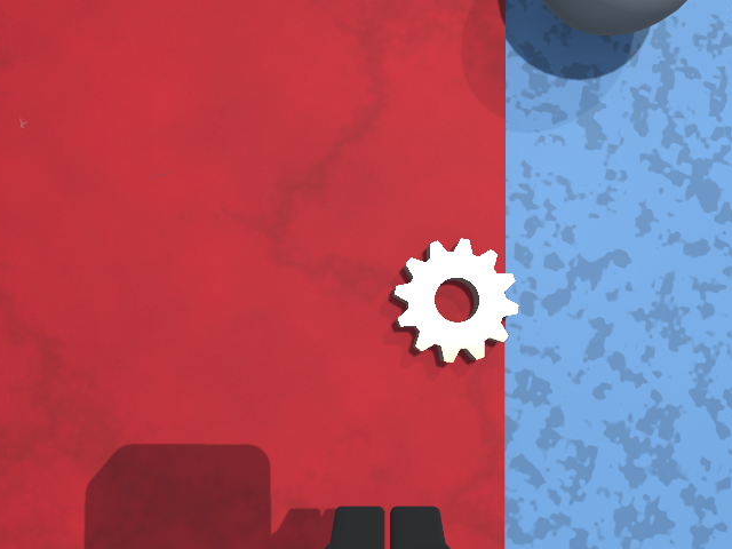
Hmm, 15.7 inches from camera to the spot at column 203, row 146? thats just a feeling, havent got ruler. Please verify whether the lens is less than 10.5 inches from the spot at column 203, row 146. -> Yes.
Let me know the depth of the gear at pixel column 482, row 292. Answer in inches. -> About 7.5 inches.
